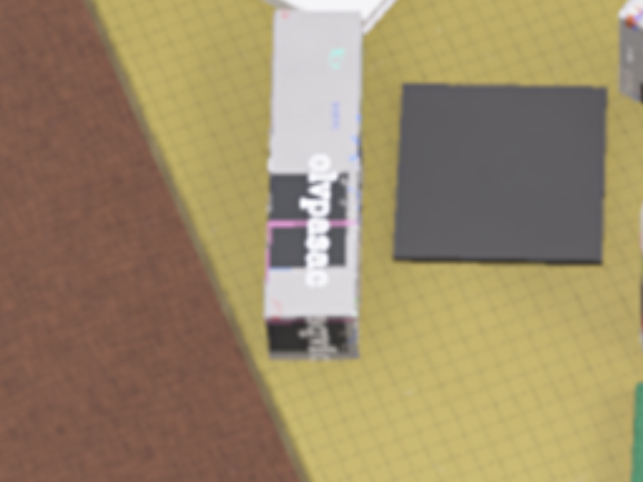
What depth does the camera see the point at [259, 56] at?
About 2.61m.
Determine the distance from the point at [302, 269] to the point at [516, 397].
About 0.12m.
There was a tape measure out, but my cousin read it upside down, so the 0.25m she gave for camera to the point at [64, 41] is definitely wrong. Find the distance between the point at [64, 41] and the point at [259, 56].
About 0.9m.
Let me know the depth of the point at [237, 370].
About 3.35m.
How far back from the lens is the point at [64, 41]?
About 3.5m.
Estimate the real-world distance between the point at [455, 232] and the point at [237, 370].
About 0.82m.
